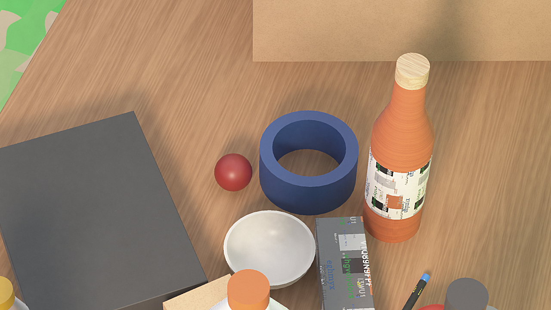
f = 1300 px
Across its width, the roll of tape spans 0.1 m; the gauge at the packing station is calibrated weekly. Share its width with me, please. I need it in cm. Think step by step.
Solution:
Real size = 10.0 cm, as given
No estimate is needed, so the answer is 10.0 cm.
